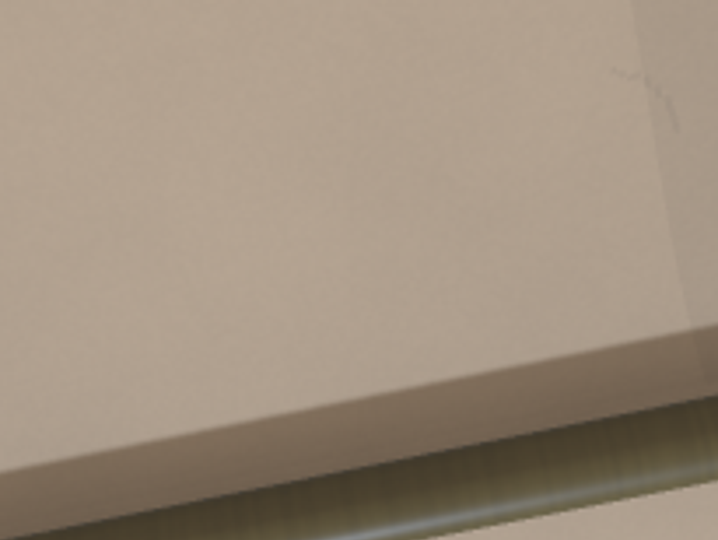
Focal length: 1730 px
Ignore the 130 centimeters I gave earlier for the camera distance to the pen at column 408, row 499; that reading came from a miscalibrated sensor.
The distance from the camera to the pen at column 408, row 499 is 16.8 centimeters.
